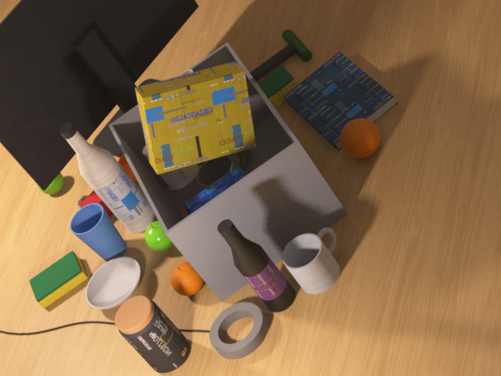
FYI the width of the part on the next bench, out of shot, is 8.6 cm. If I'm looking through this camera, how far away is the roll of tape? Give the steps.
Physical size ≈ 11.2 cm
Edge pixels: (215, 349), (262, 312)
Size in pixels = √((262 - 215)² + (349 - 312)²) = 60 px
Focal length ≈ 1410 px
Distance = focal length · physical size / size in pixels = 1410 · 11.2 / 60 = 263.2 cm
